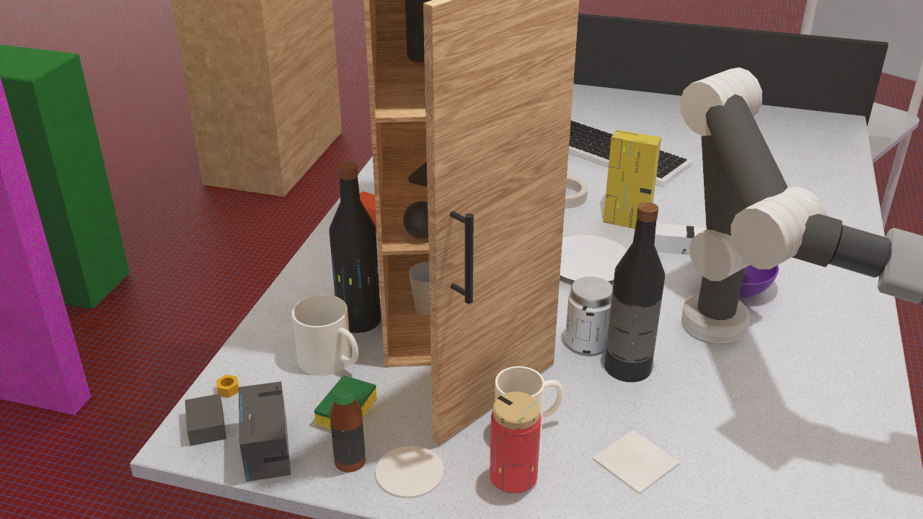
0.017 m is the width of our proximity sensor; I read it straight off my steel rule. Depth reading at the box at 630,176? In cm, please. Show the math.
Real span ≈ 9.2 cm
Edge pixels: (607, 176), (654, 182)
Span in the image = √((654 - 607)² + (182 - 176)²) = 47 px
Focal length ≈ 950 px
Depth = focal length · real span / span in the image = 950 · 9.2 / 47 = 186.0 cm
